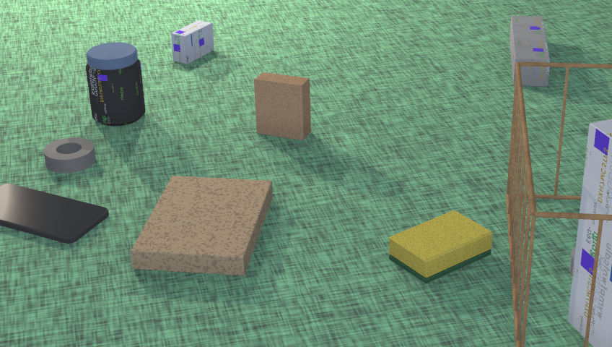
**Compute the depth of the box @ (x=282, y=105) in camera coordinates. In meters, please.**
1.383 metres

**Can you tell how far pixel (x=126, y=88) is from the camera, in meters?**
1.423 metres

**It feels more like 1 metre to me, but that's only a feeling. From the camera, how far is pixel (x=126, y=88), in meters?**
1.423 metres

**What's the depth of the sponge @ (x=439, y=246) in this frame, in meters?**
1.103 metres

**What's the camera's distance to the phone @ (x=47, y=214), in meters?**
1.223 metres

